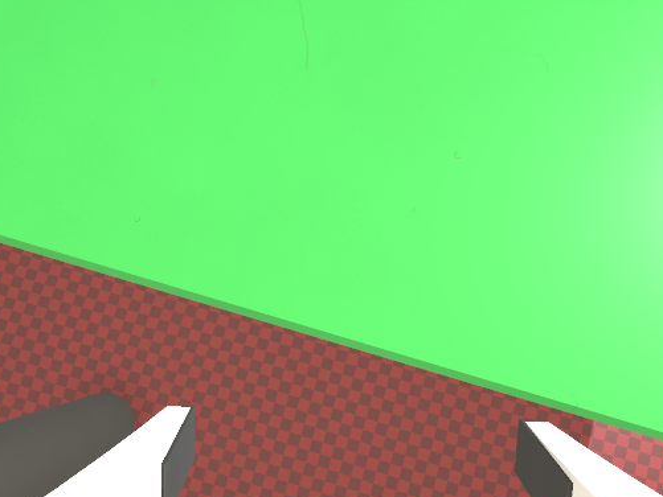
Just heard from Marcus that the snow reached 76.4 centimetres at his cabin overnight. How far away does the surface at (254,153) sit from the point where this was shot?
15.1 centimetres from the camera.
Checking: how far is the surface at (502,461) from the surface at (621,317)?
~75 centimetres
